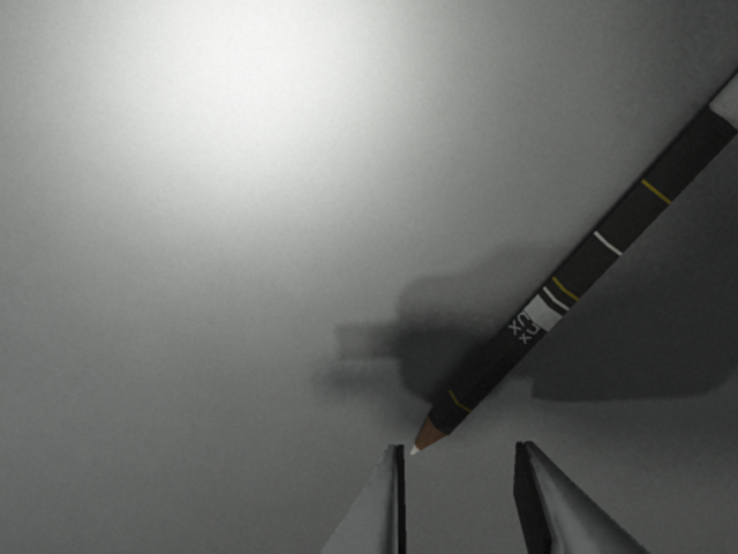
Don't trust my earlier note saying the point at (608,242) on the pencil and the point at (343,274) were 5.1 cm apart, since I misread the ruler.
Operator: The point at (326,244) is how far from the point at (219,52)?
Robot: About 5 cm
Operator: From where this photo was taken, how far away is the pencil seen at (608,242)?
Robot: About 14.3 cm
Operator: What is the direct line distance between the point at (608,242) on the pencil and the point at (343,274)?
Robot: About 6.5 cm
